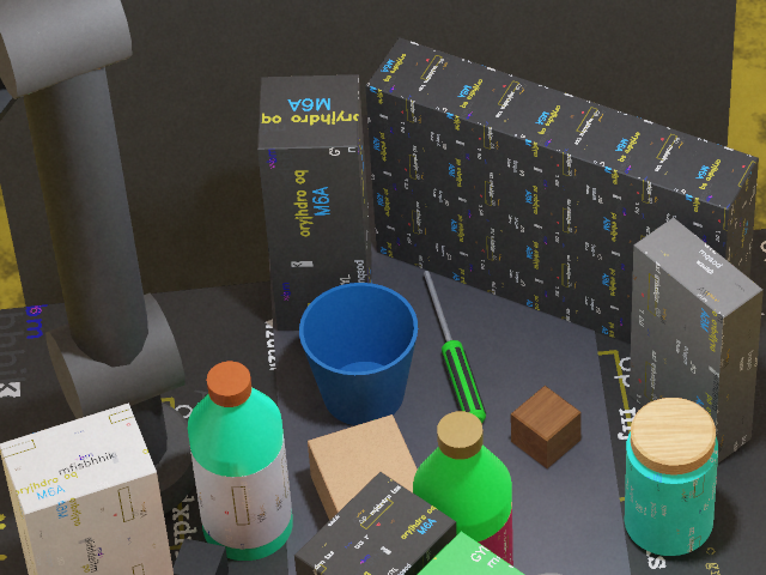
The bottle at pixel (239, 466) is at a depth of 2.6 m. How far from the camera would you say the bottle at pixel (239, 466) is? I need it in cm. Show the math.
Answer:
Depth = 260.0 cm, as given
No estimate is needed, so the answer is 260.0 cm.
